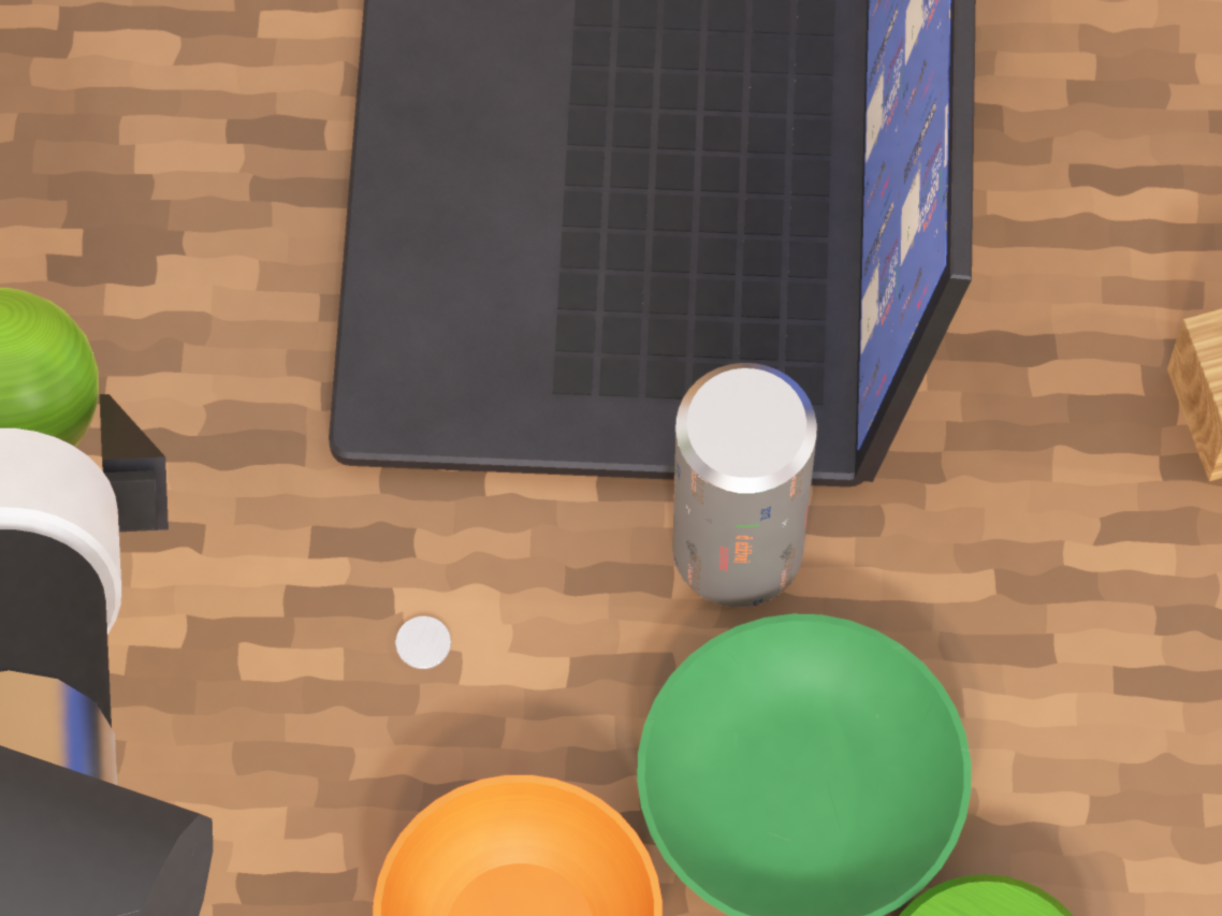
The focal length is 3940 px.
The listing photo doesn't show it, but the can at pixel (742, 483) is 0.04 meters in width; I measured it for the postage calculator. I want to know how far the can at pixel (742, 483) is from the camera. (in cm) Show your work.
True size = 4.0 cm (your figure)
Edge pixels: (674, 483), (810, 487)
Size in pixels = sqrt((810 - 674)^2 + (487 - 483)^2) = 136 px
Distance from the camera = focal length * true size / size in pixels = 3940 * 4.0 / 136 = 115.9 cm
